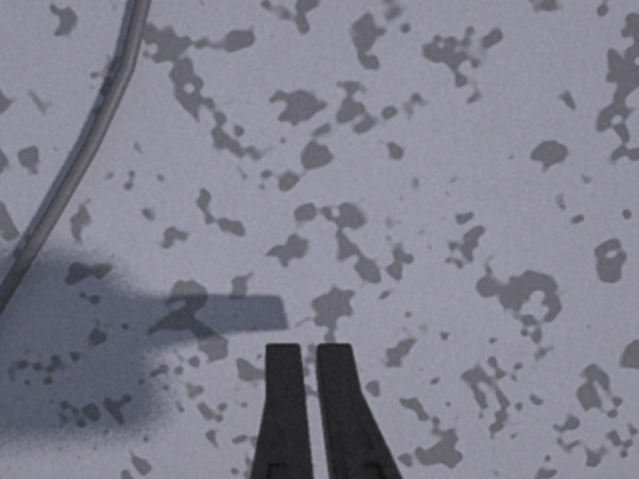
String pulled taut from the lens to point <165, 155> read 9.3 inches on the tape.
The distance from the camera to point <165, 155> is 9.3 inches.
